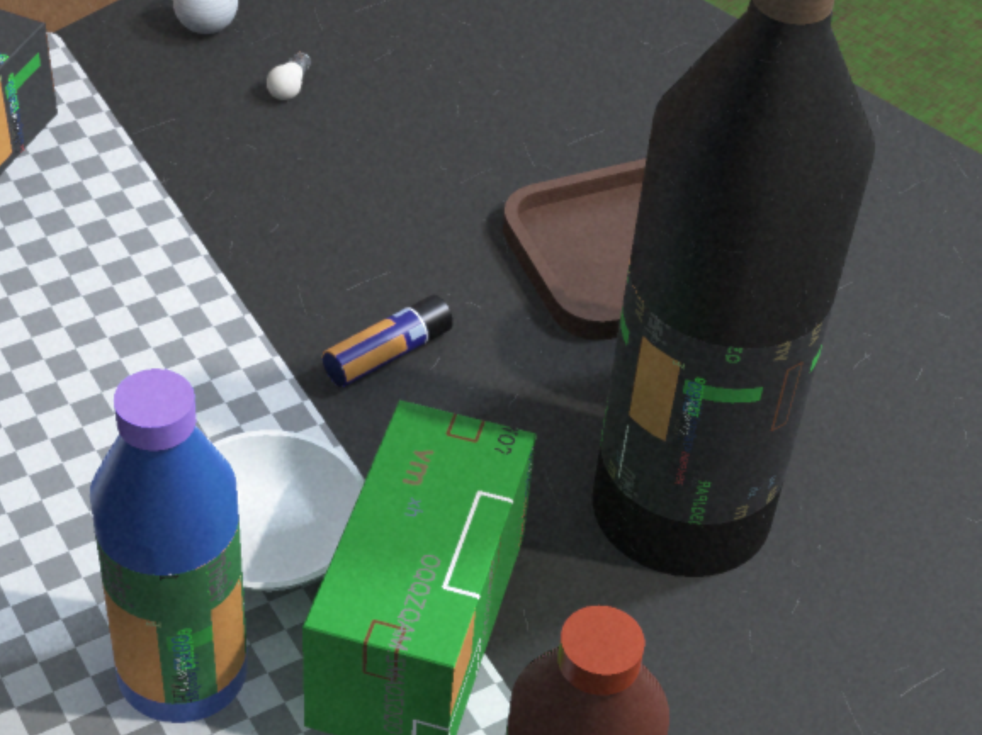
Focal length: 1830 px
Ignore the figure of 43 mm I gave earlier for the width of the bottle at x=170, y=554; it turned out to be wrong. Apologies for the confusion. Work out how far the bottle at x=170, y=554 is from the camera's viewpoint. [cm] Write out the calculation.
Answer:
Physical span ≈ 5.6 cm
Edges: (97, 550), (239, 540)
Apparent span = sqrt((239 - 97)^2 + (550 - 540)^2) = 142 px
Distance = focal length * physical span / apparent span = 1830 * 5.6 / 142 = 72.2 cm
